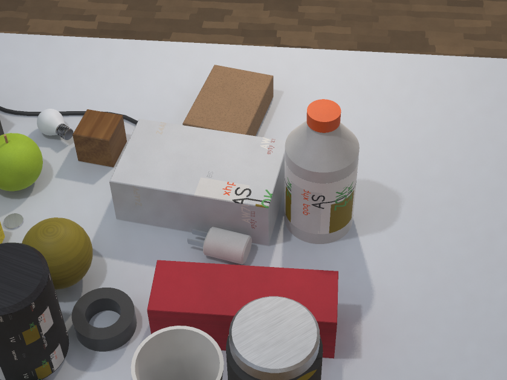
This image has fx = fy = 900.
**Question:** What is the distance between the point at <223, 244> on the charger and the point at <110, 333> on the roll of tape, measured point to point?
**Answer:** 14 cm

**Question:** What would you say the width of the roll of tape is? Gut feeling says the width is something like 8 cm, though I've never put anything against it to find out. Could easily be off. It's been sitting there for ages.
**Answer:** 6 cm

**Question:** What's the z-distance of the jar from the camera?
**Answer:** 62 cm

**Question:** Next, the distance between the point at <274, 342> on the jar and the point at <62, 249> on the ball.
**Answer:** 26 cm

